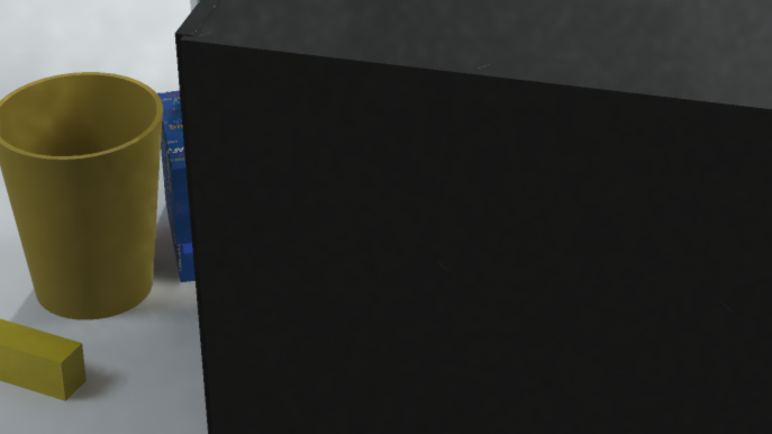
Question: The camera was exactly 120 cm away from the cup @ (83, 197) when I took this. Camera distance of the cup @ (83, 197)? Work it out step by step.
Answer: Depth = 120.0 cm (your figure)
So the depth is 120.0 cm.
